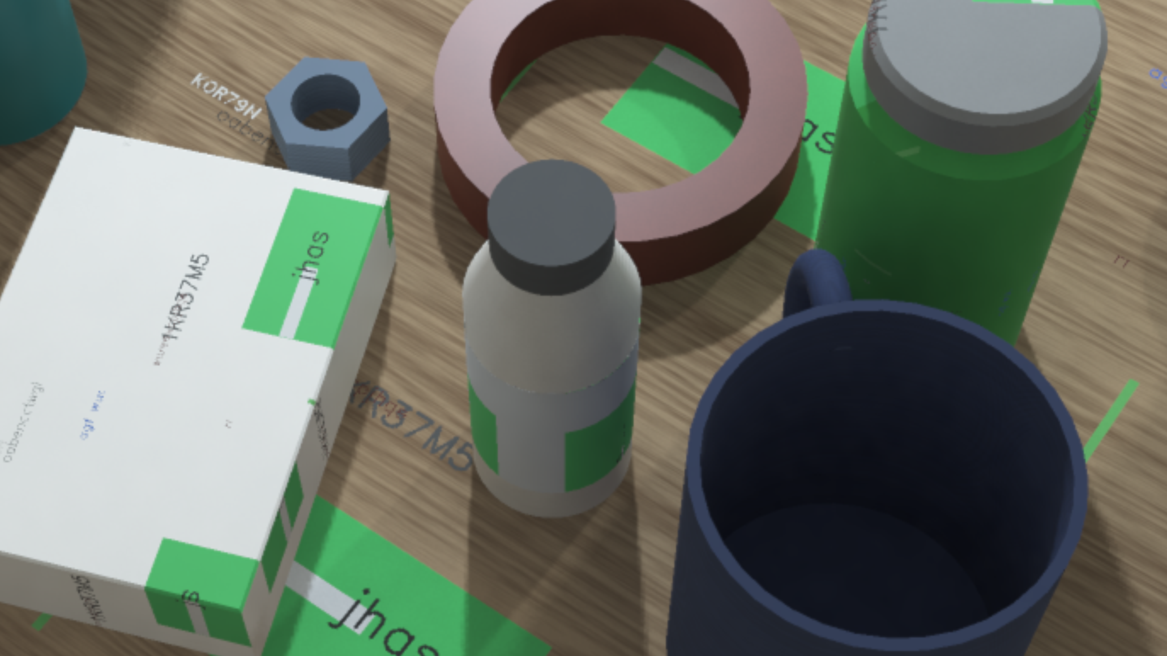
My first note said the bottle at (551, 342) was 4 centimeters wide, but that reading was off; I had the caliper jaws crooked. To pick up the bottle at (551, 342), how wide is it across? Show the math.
Distance from the camera ≈ 54.0 cm
Edges: (466, 339), (637, 339)
Size in the image = 637 - 466 = 171 px
Focal length ≈ 2200 px
Physical size = distance from the camera * size in the image / focal length = 54.0 * 171 / 2200 = 4.2 cm
